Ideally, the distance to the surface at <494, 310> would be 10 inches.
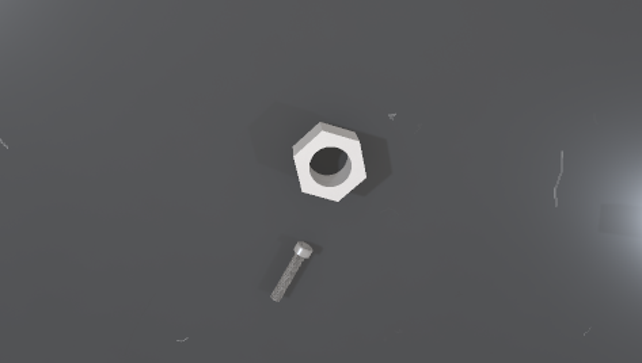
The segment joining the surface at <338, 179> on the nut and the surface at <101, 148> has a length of 5 inches.
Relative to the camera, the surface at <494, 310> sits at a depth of 13 inches.
